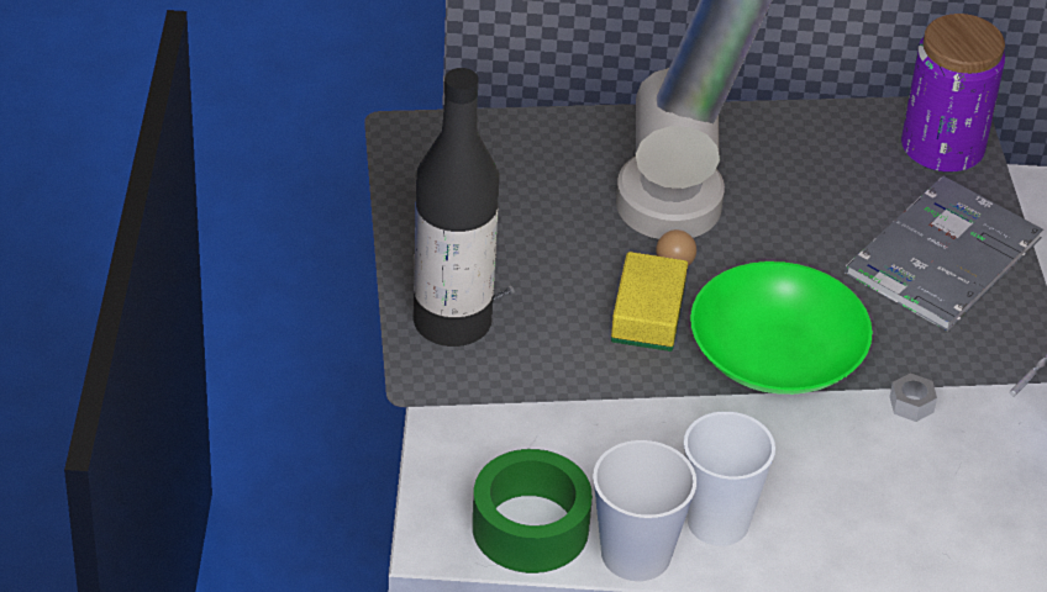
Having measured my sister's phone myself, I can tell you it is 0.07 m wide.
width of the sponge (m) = 0.06
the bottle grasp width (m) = 0.07
